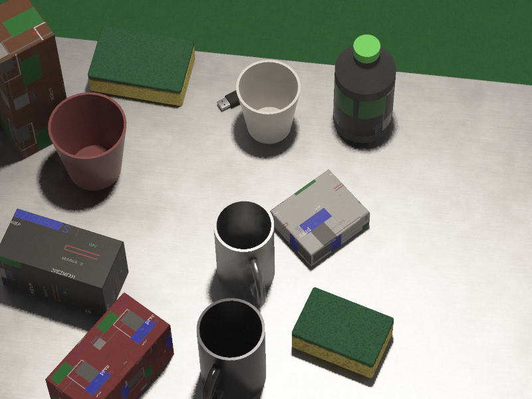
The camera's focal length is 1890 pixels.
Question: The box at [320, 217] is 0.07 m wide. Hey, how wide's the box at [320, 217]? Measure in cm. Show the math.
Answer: True span = 7.0 cm (as stated)
There's nothing to calculate: the width is 7.0 cm.
